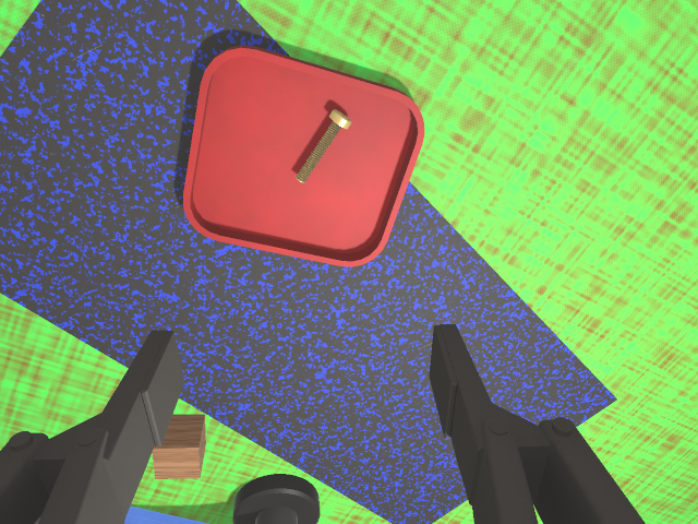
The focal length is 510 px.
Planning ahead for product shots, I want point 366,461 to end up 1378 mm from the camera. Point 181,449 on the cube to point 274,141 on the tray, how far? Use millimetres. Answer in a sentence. A straight line from point 181,449 on the cube to point 274,141 on the tray would be 275 millimeters long.
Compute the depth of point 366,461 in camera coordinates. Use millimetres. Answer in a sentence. Relative to the camera, point 366,461 sits at a depth of 527 millimeters.
